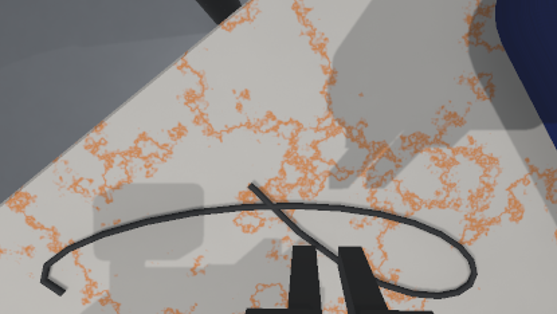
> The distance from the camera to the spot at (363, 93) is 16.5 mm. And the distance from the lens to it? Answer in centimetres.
About 16.5 cm, going by the photo. Is 16.5 mm a typo?
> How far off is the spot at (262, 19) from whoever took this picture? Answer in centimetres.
Around 16.1 cm.
